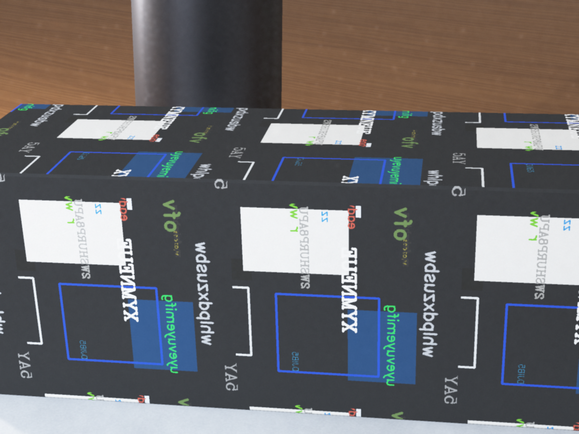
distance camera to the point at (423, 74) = 130.7 cm
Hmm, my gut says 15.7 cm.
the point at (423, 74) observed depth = 130.7 cm
